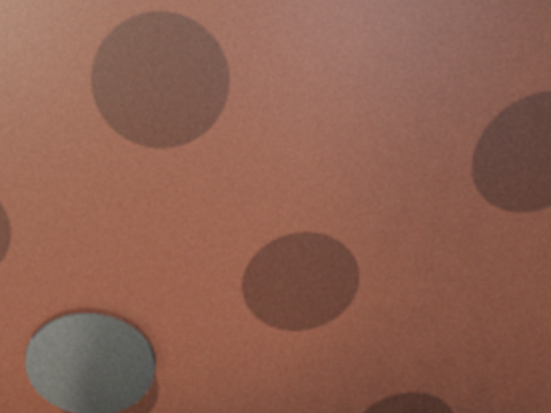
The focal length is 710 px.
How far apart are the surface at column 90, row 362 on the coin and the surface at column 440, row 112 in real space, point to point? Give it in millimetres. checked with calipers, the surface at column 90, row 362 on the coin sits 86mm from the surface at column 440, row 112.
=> 86 mm
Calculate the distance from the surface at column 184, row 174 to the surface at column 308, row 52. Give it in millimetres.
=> About 31 mm
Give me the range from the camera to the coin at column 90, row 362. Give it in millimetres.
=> About 147 mm
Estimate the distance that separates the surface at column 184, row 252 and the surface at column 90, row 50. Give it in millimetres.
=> About 43 mm
